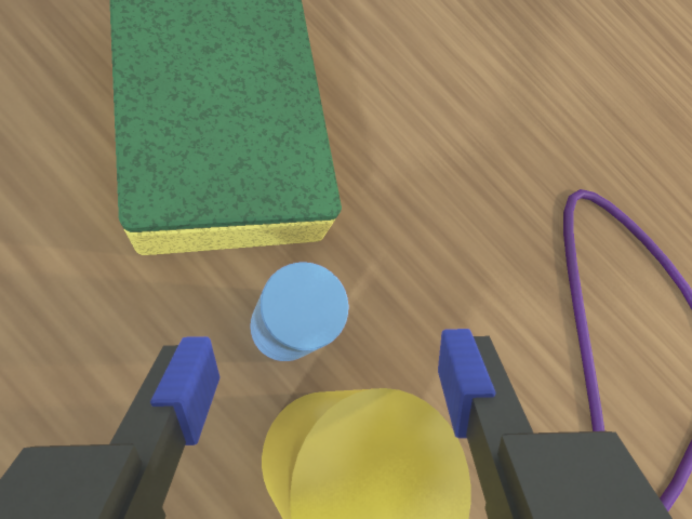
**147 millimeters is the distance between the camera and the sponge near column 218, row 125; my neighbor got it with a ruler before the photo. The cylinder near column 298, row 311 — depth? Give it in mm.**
125 millimeters

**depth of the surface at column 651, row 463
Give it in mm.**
191 millimeters

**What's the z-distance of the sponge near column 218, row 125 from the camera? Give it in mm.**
147 millimeters

